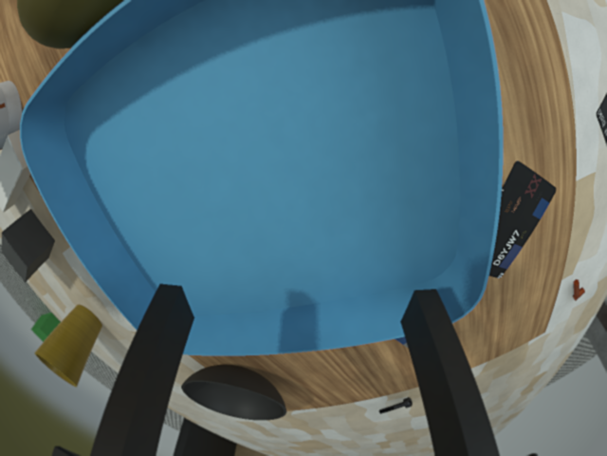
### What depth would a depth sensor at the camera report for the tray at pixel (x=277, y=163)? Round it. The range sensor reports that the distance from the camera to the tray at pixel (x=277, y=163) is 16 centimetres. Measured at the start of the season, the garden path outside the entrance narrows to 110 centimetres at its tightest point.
You said it's 16 centimetres.

